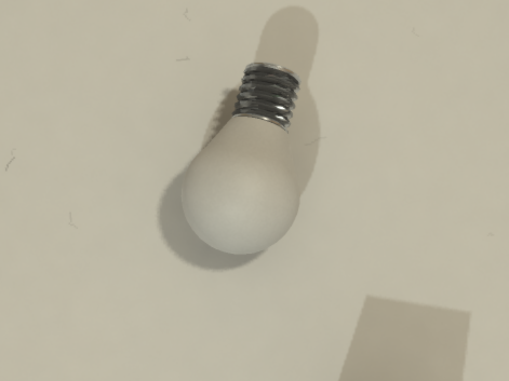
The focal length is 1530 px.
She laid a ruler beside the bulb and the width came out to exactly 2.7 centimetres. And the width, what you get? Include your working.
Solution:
Real span = 2.7 cm (as stated)
No estimate is needed, so the answer is 2.7 cm.
